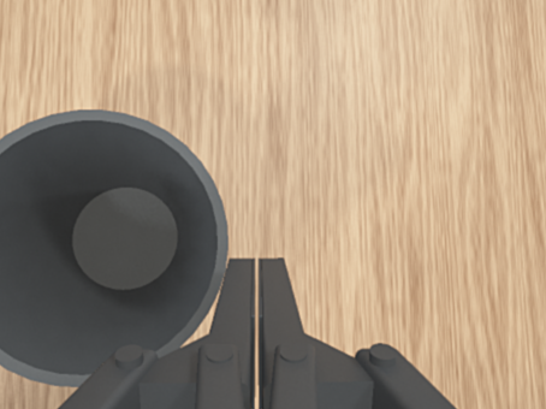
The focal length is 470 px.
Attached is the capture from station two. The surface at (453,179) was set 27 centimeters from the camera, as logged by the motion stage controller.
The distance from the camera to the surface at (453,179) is 27 centimeters.
